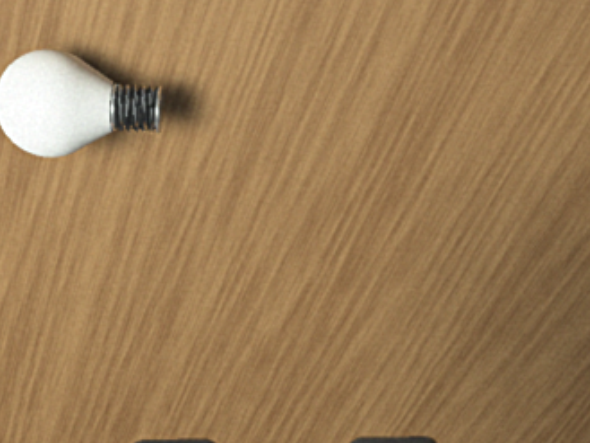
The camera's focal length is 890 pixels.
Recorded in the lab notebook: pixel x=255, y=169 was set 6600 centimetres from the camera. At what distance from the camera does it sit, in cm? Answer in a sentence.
About 24.6 centimetres, going by the photo. Is 6600 centimetres a typo?
